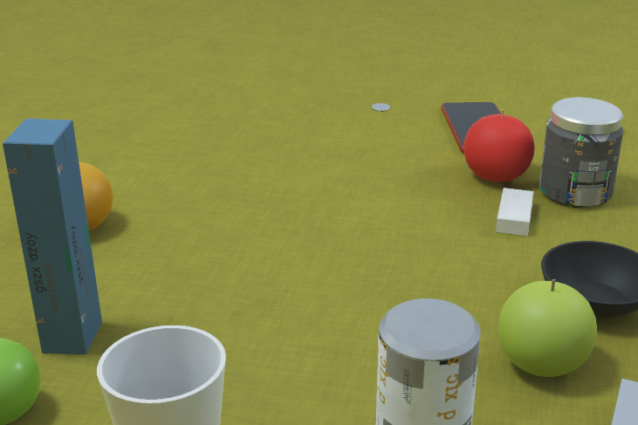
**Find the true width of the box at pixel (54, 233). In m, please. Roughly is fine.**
Around 0.05 meters

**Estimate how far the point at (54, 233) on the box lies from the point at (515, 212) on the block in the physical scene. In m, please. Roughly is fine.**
Around 0.46 meters

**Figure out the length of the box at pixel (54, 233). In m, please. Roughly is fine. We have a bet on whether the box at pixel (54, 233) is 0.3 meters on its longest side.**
Around 0.19 meters

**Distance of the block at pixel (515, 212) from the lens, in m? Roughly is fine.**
Around 0.95 meters

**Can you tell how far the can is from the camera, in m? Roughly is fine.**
Around 0.57 meters

